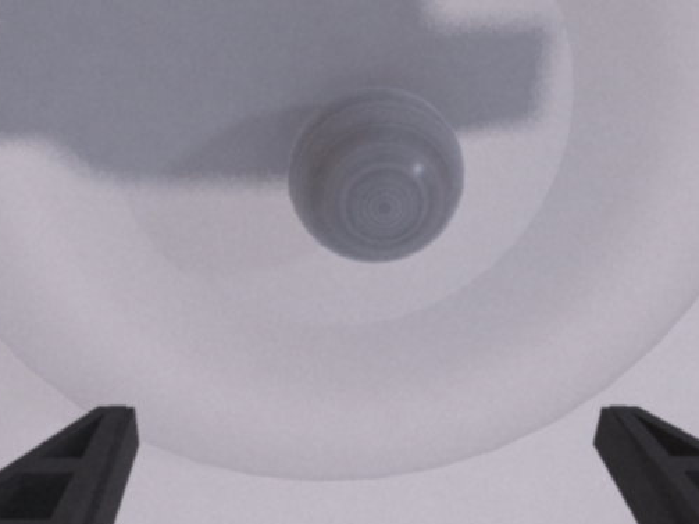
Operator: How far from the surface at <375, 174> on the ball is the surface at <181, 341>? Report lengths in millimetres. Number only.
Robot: 90
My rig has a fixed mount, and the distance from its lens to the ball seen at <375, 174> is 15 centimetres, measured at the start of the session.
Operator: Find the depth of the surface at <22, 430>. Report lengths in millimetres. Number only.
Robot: 234
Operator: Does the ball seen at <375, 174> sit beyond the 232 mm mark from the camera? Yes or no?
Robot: no
